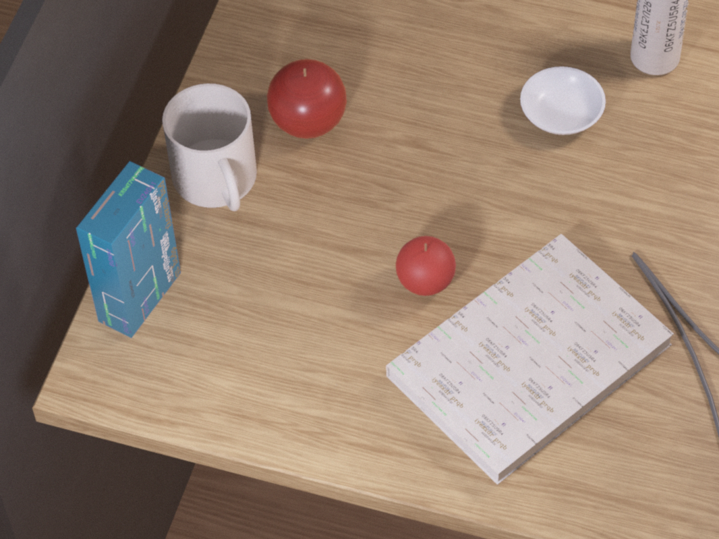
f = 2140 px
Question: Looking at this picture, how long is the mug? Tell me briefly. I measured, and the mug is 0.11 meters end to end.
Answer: The stated value is 0.11 meters.

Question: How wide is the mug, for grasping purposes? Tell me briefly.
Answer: 0.08 meters

